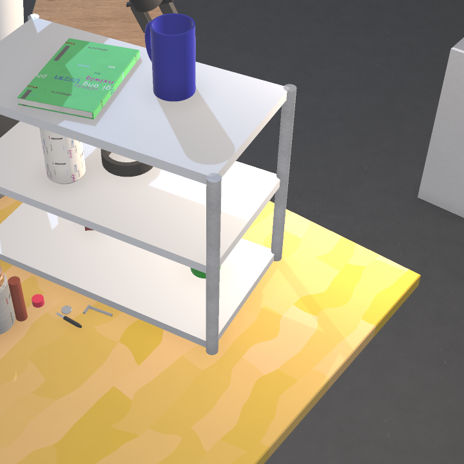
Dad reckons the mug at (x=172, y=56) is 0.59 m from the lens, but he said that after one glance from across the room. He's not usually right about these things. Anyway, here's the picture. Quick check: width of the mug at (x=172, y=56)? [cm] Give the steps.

Distance from the camera: about 124.8 cm
Edges: (150, 58), (195, 57)
Size in the image = sqrt((195 - 150)^2 + (58 - 57)^2) = 45 px
Focal length: about 850 px
Real size = distance from the camera * size in the image / focal length = 124.8 * 45 / 850 = 6.6 cm
